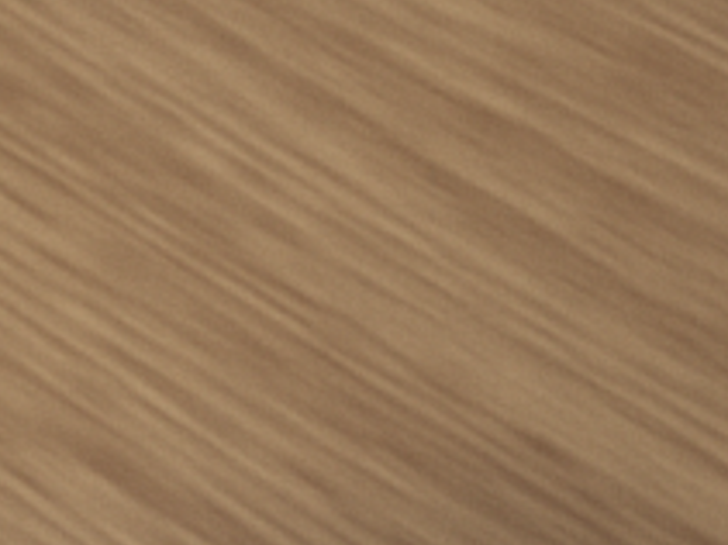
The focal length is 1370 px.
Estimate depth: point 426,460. 36.7 cm
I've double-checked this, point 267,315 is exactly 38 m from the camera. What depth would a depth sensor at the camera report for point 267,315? I think there's been a mix-up: it looks like 38 cm, not 38 m.
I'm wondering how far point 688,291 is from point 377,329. 8.7 cm
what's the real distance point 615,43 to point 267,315 13.6 cm
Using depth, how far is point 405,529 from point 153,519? 6.5 cm
